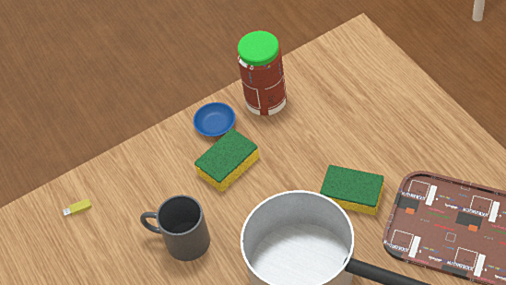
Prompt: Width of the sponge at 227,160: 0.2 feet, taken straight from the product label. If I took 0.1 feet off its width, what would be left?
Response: 0.1 feet.

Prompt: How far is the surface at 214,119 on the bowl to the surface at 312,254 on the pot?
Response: 1 foot.

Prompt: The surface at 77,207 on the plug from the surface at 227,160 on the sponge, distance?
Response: 0.8 feet.

